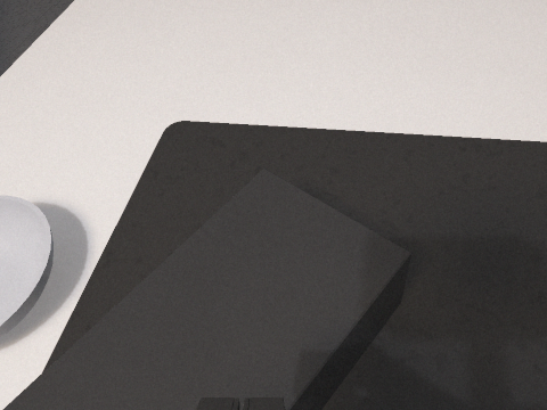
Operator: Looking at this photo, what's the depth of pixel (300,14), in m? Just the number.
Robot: 0.449
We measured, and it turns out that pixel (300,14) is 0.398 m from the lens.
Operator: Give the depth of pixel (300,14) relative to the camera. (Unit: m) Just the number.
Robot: 0.398
